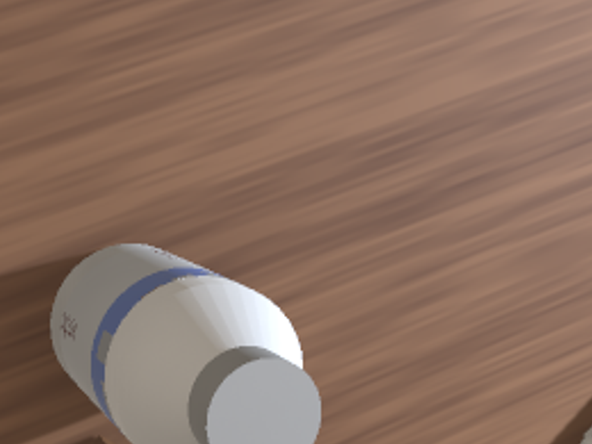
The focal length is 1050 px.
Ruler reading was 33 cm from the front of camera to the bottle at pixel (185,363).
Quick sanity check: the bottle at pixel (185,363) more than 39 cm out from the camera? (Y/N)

N

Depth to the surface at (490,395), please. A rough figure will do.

53 cm

